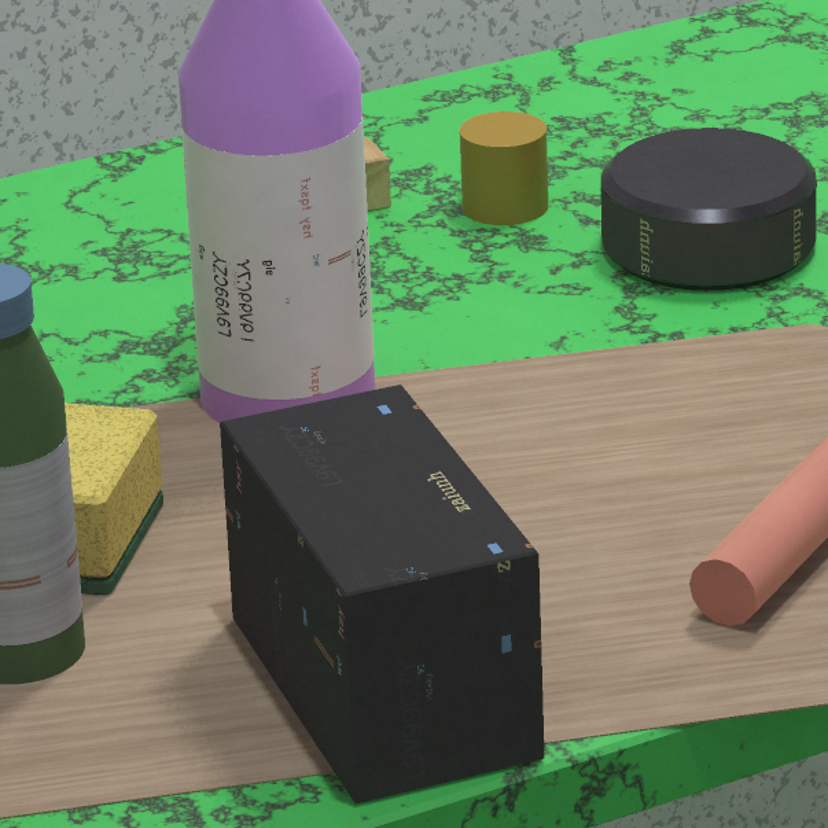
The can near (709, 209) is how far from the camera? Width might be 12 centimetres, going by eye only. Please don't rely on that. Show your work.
Actual size ≈ 8.4 cm
Endpoints: (602, 209), (816, 209)
Size in pixels = 816 - 602 = 214 px
Focal length ≈ 4110 px
Distance from the camera = focal length × actual size / size in pixels = 4110 × 8.4 / 214 = 161.3 cm
